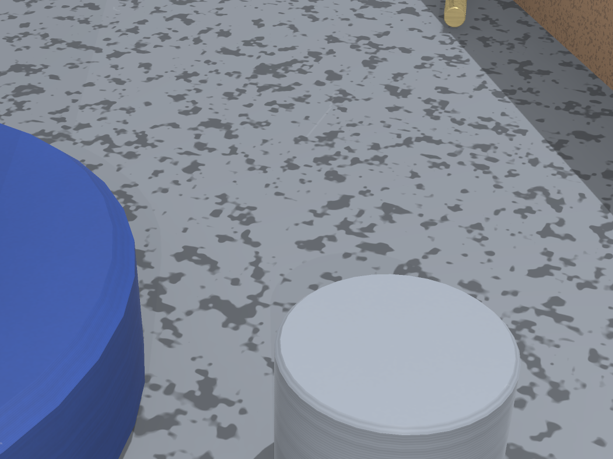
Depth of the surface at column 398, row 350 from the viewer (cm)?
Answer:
16.8 cm
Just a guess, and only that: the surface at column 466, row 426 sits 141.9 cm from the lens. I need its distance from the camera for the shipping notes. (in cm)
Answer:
15.5 cm
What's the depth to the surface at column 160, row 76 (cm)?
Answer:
33.9 cm
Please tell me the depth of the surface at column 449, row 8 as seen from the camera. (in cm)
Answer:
36.9 cm
